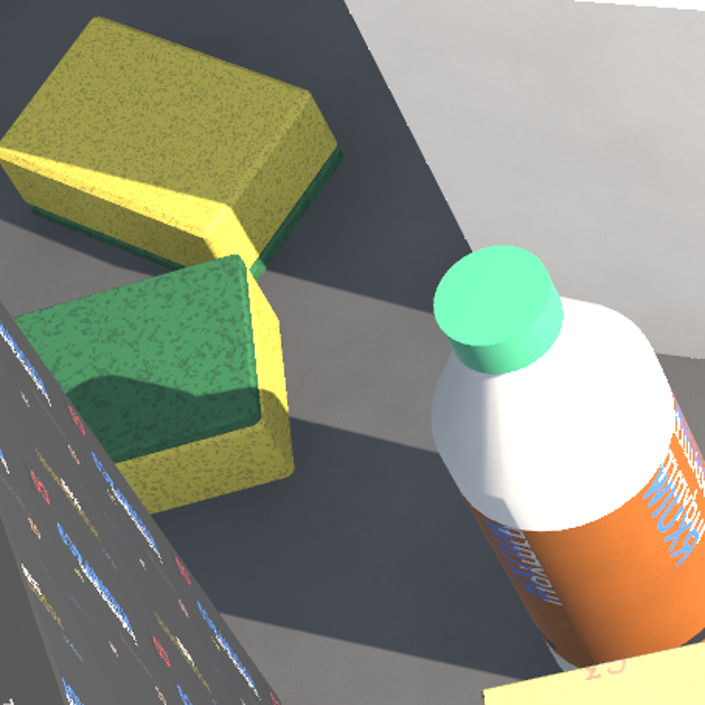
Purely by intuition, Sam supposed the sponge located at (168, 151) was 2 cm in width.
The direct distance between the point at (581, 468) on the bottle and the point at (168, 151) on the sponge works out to 25.8 cm.
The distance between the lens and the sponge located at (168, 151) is 113.7 cm.
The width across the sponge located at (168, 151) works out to 6.7 cm.
